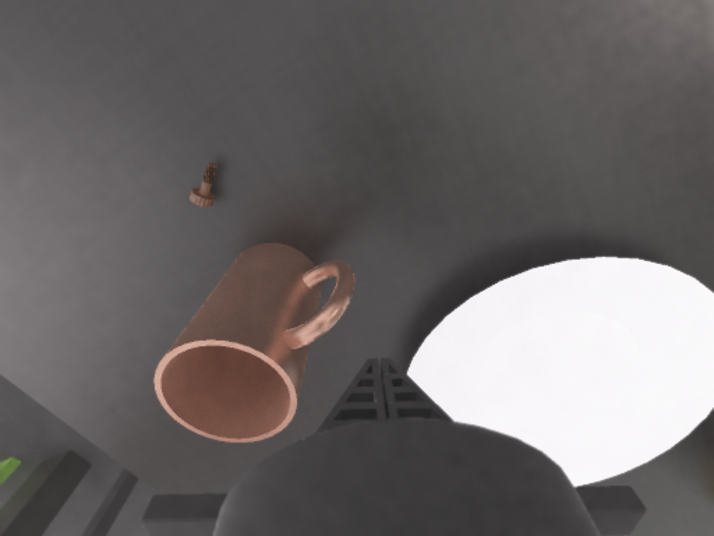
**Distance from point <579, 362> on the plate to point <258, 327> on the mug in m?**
0.258

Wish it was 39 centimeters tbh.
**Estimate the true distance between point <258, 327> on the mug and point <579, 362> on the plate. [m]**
0.258

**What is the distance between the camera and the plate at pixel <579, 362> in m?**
0.286

